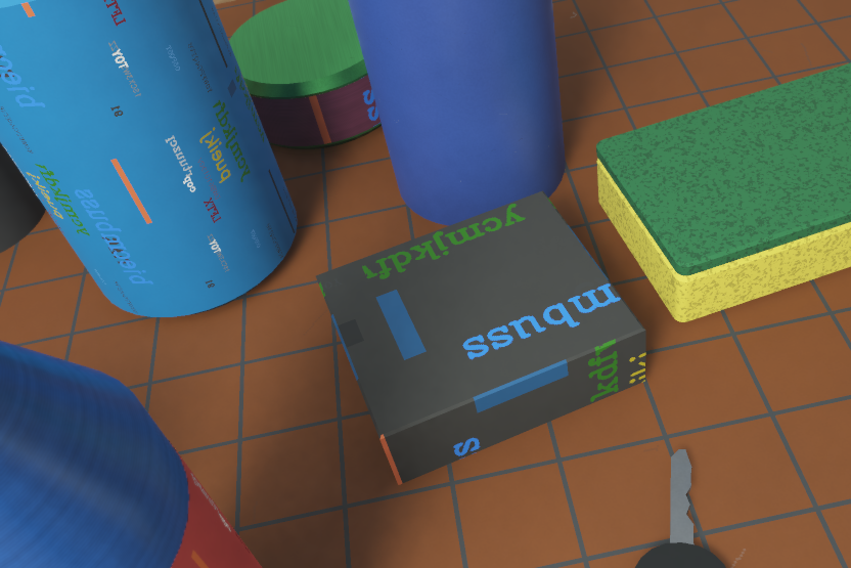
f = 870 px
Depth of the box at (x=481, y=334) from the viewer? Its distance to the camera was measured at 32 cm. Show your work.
Distance = 32.0 cm (given)
Answer: 32.0 cm
